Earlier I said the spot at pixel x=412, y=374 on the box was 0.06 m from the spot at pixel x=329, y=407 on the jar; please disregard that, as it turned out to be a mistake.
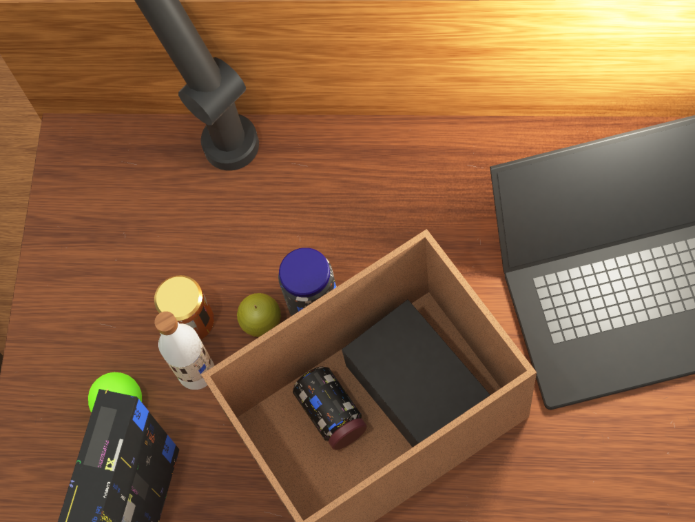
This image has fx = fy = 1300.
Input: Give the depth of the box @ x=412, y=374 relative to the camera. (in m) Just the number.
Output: 1.91
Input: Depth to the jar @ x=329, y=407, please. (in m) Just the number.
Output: 1.92
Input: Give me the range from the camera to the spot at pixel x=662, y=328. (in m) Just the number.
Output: 1.98
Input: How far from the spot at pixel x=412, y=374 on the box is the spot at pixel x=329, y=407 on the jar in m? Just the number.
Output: 0.13
